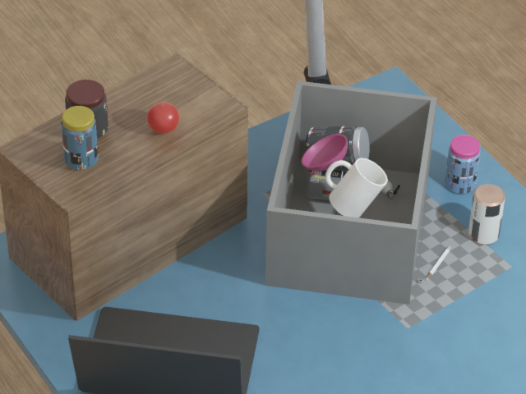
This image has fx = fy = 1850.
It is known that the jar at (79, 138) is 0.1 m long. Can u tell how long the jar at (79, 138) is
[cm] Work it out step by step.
Physical size ≈ 10.0 cm (as stated)
So the length is 10.0 cm.
